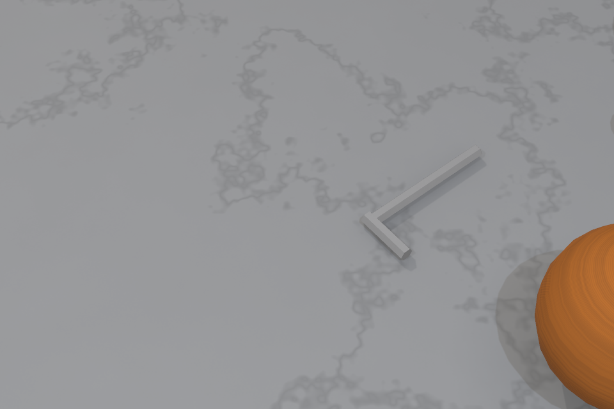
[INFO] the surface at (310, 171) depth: 477 mm
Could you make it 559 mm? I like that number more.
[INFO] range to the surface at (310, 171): 477 mm
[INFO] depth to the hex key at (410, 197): 460 mm
